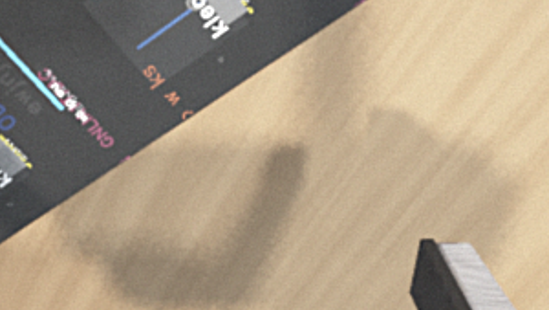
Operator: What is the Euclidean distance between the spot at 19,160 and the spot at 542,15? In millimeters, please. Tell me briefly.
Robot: Roughly 124 mm in a straight line.
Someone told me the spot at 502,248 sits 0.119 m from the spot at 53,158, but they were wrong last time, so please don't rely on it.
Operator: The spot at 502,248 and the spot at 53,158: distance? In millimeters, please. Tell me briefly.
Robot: 126 mm or so.
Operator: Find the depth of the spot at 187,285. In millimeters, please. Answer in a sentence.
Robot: It's 200 mm away.
